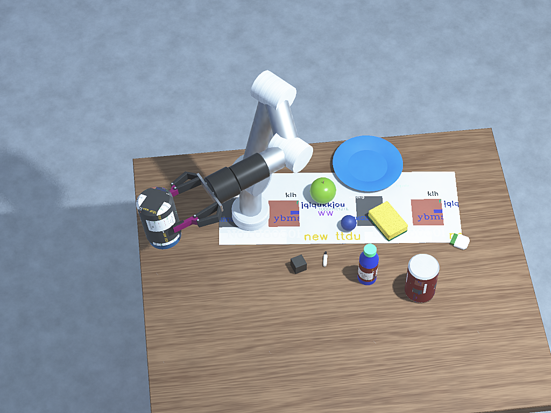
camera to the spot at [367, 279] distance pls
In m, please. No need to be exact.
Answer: 3.4 m
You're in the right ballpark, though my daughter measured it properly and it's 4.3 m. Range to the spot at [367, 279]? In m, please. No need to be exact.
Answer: 4.3 m
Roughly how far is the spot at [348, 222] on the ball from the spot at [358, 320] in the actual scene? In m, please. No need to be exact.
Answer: 0.3 m
